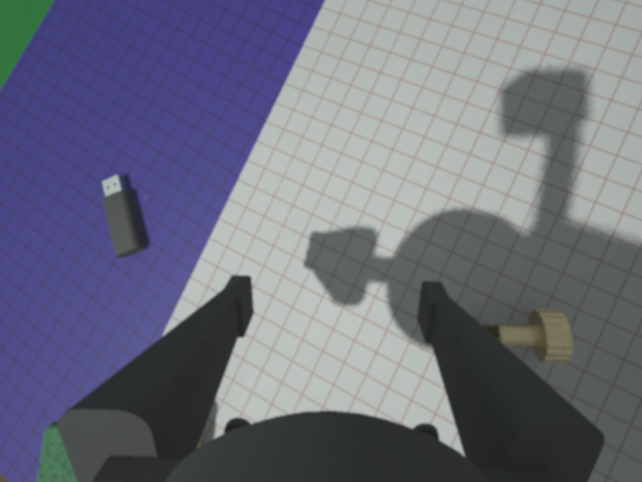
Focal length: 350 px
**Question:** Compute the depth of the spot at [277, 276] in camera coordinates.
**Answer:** I'd say 20.5 centimetres.

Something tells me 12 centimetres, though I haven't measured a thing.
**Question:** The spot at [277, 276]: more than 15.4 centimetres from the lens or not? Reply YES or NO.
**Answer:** YES

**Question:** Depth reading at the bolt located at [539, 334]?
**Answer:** I'd estimate 15.6 centimetres.

